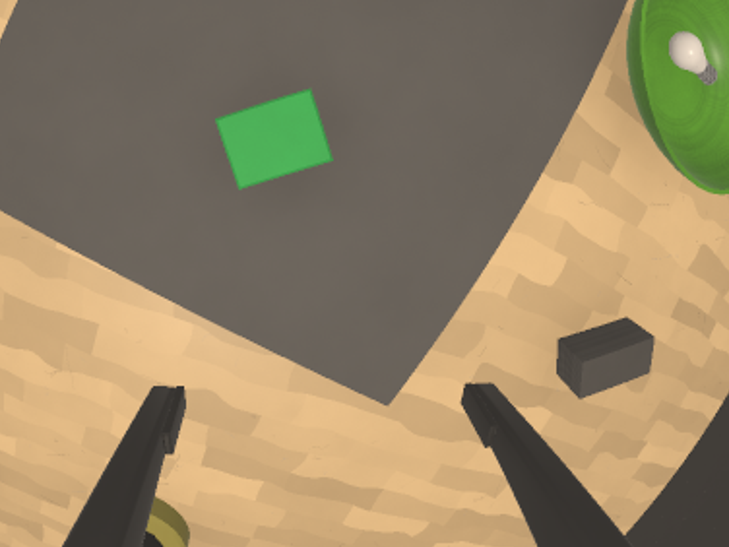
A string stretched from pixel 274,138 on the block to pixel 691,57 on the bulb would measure 267 millimeters.
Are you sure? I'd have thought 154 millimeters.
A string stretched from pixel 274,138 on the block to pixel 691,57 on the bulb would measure 267 millimeters.
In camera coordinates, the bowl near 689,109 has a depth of 266 millimeters.
